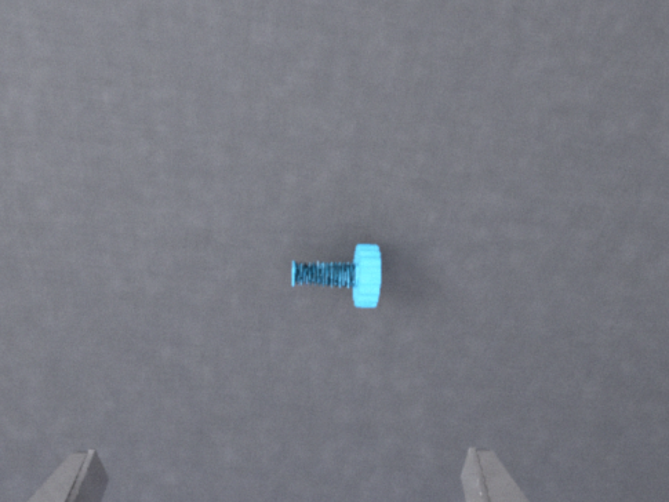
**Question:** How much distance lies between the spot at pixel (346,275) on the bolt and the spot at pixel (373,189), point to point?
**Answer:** 4 centimetres

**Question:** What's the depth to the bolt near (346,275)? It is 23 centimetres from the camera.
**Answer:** 23 centimetres

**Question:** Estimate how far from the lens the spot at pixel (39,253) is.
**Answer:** 23.7 centimetres

